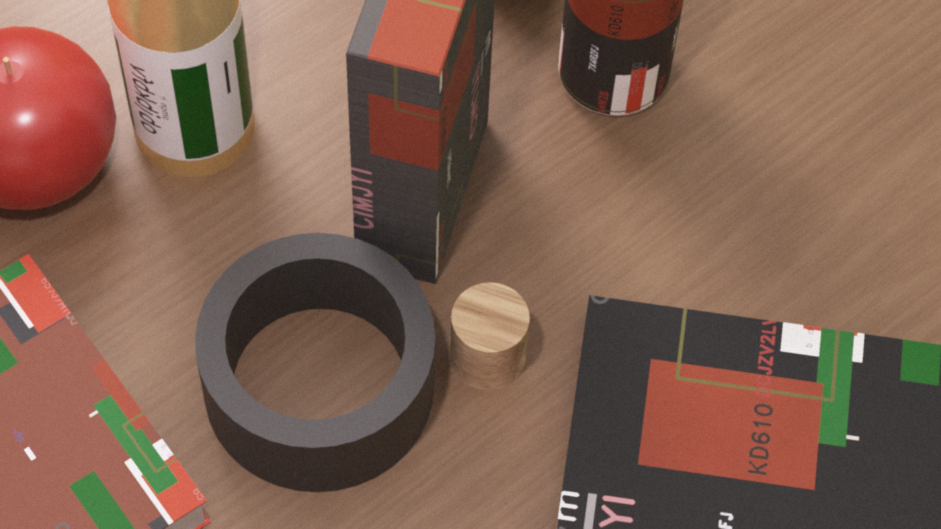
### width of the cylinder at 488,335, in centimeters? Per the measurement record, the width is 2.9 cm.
2.9 cm

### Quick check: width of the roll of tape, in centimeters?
8.8 cm

